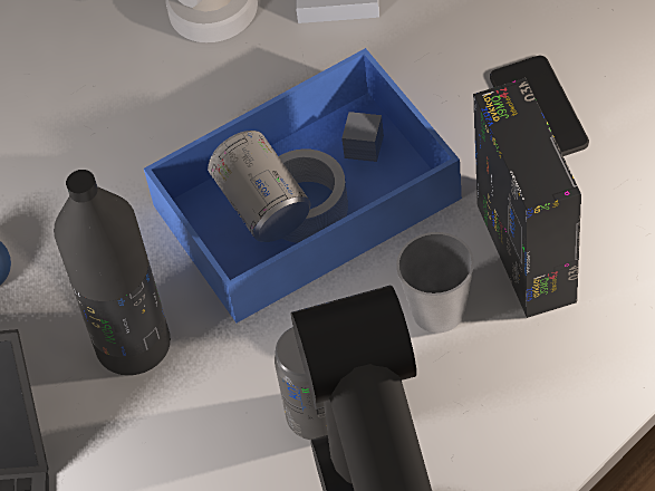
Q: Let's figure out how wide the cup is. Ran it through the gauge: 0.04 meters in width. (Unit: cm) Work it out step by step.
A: Real size ≈ 4.0 cm, as given
There's nothing to calculate: the width is 4.0 cm.
